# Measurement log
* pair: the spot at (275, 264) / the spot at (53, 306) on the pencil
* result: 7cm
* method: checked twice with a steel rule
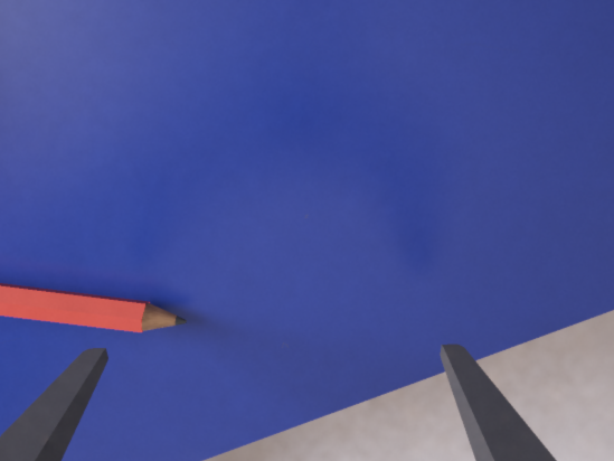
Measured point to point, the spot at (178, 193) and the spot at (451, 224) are 8cm apart.
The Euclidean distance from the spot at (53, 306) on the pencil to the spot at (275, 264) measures 7cm.
